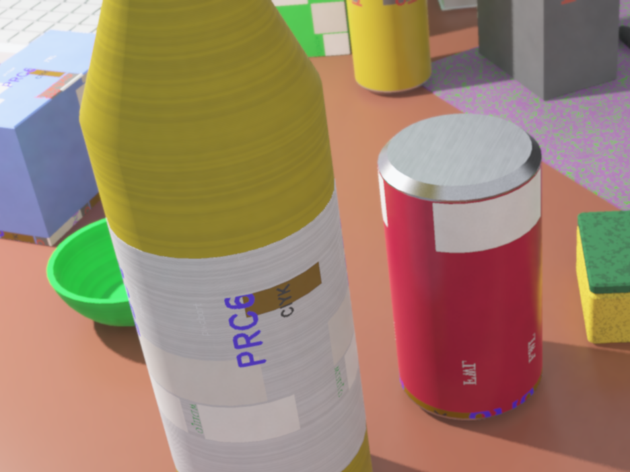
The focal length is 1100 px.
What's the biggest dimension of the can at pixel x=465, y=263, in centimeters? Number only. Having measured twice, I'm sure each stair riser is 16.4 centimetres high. 13.2
